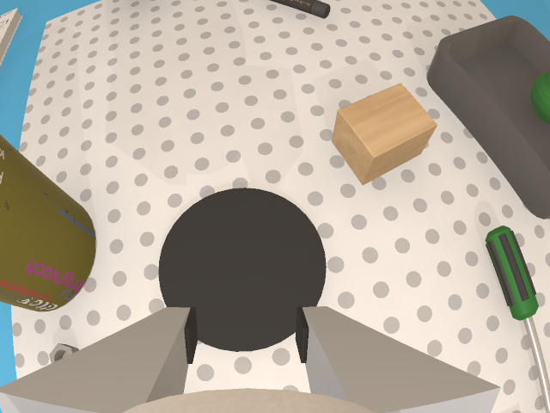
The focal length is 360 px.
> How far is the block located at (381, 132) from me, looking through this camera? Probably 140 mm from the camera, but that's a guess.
Estimated at 181 mm.
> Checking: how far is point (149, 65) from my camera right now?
Estimated at 249 mm.
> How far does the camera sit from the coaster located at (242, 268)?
I'd say 184 mm.
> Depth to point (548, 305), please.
Maybe 171 mm.
